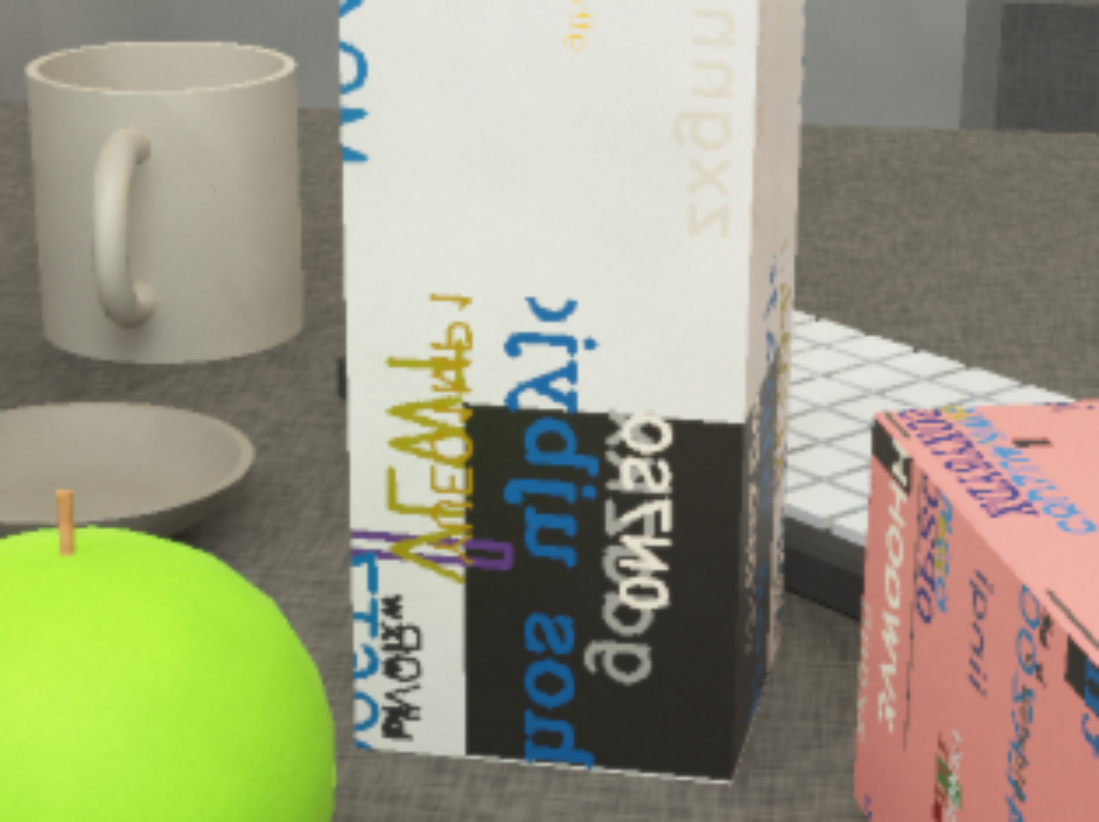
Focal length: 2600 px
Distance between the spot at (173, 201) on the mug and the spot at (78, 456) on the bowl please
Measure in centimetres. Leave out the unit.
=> 10.8
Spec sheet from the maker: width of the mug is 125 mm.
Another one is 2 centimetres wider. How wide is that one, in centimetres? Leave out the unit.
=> 14.5
